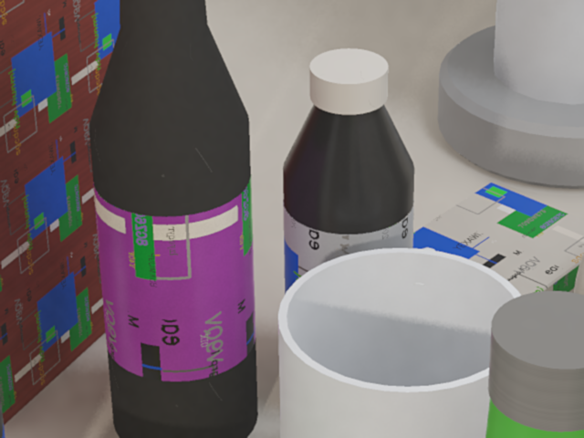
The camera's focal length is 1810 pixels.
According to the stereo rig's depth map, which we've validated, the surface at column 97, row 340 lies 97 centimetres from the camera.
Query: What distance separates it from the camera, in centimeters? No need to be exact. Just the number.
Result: 97
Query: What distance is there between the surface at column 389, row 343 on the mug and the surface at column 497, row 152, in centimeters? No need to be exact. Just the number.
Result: 27
